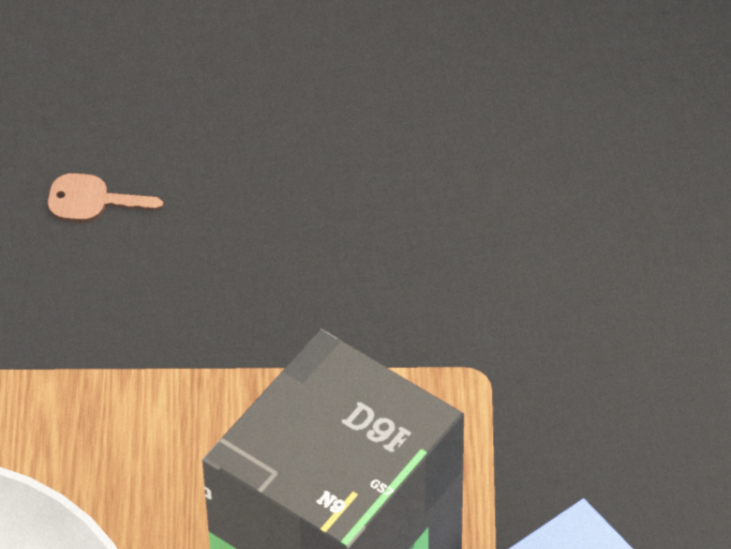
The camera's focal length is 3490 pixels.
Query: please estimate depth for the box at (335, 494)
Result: Its depth is about 124 cm.
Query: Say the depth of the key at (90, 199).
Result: 148 cm, roughly.
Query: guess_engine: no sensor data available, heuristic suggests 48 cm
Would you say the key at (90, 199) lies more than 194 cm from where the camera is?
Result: No.
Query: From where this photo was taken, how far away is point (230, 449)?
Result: I'd estimate 125 cm.
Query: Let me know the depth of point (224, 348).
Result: Maybe 144 cm.
